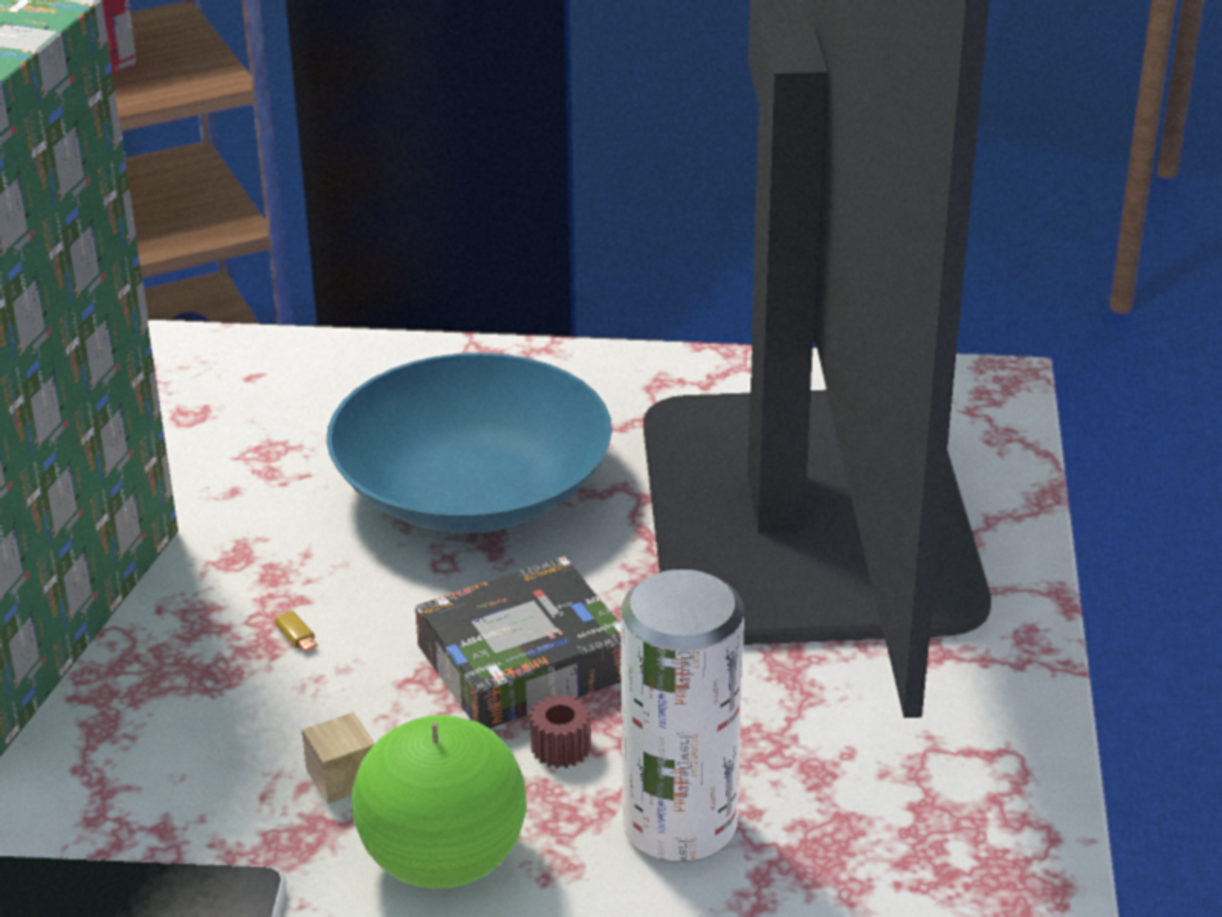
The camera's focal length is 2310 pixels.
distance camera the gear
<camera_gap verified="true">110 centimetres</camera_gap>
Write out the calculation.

Depth ≈ 110.0 cm (your figure)
So the depth is 110.0 cm.
